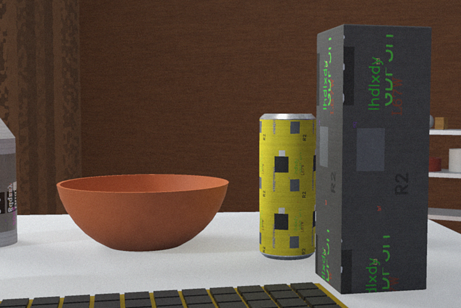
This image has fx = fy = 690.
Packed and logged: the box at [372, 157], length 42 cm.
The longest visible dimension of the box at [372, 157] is 42 cm.
